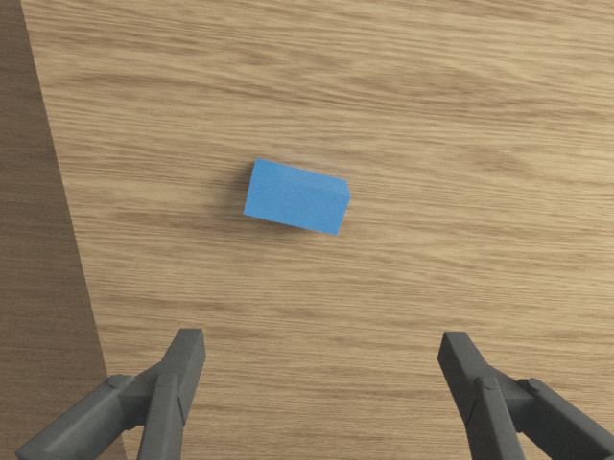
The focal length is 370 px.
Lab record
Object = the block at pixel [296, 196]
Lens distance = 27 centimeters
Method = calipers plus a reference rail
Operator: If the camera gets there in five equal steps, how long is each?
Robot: 5.4 centimeters.
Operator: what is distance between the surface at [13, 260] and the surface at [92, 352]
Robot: 43.4 centimeters.
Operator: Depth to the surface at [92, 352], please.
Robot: 137.9 centimeters.
